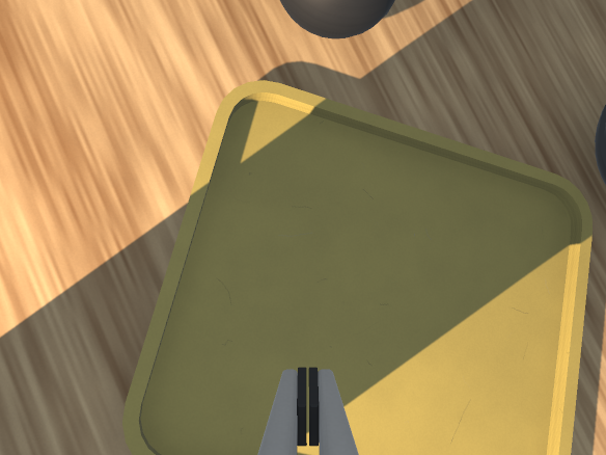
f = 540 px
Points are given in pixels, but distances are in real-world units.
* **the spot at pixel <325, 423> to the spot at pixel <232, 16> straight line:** 20.9 cm
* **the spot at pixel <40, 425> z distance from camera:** 20.8 cm
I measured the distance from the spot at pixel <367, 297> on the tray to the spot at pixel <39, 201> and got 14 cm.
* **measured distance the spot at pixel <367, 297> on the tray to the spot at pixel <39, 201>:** 14 cm
